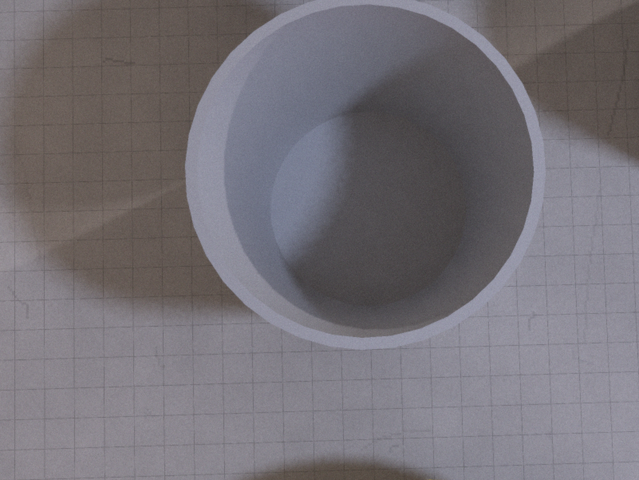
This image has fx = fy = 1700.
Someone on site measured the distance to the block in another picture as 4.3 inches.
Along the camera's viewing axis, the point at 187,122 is 20.2 inches out.
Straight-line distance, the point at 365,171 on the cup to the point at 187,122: 2.2 inches.
